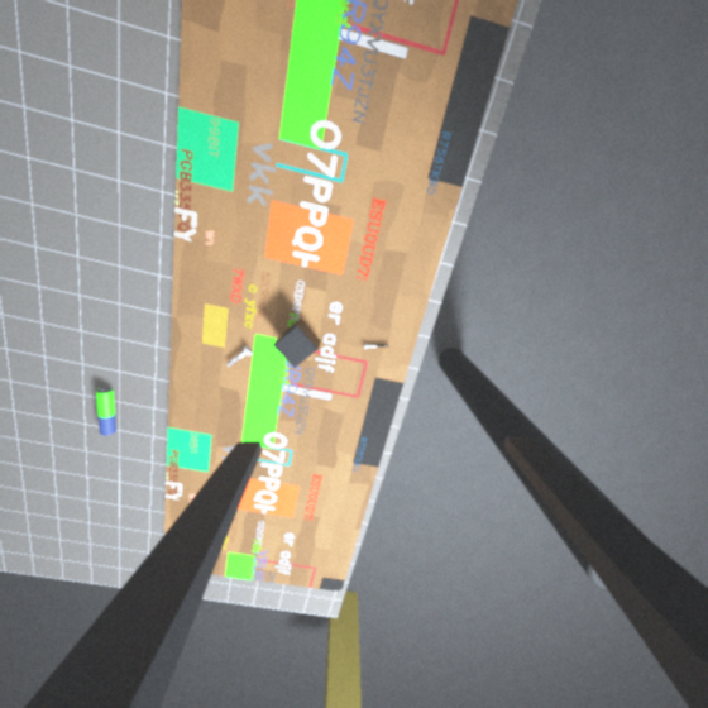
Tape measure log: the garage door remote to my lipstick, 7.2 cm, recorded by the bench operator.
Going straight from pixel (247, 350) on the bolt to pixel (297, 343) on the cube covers 5.8 cm.
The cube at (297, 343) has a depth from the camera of 29.2 cm.
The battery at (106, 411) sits 33.3 cm from the camera.
